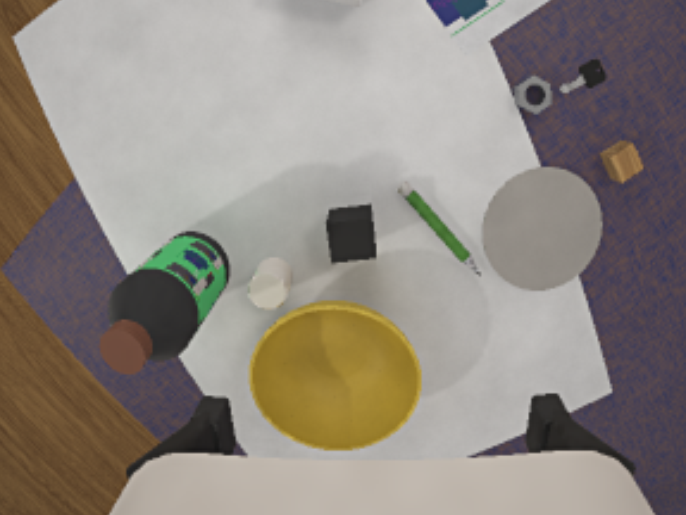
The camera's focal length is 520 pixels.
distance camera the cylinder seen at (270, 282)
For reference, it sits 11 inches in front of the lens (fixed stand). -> 11 inches
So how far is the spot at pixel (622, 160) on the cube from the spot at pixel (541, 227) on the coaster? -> around 2.4 inches
